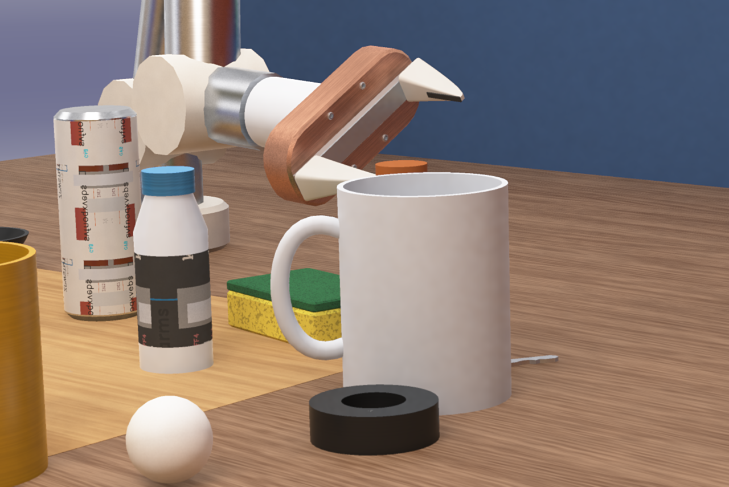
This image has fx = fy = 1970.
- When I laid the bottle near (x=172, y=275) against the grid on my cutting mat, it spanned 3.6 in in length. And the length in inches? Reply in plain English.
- Along its longest axis, the bottle near (x=172, y=275) measures 3.6 in.
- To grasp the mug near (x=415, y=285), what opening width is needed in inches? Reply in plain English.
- Edge to edge, the mug near (x=415, y=285) spans 3.8 in.
